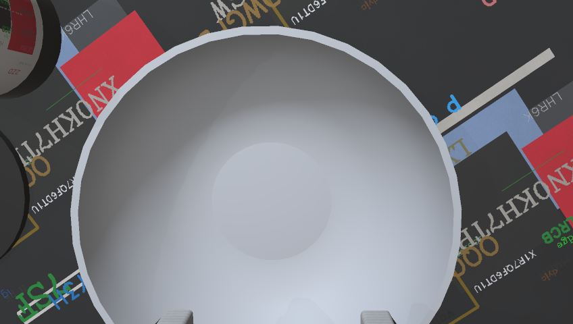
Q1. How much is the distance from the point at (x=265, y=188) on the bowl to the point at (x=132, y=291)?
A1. About 7.7cm.

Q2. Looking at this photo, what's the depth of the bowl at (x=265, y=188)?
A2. About 20.5cm.

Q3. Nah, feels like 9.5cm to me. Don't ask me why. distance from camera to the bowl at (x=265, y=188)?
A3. About 20.5cm.

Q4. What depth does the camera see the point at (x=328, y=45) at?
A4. About 15.1cm.

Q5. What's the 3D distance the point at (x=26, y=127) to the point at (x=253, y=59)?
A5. About 12.8cm.

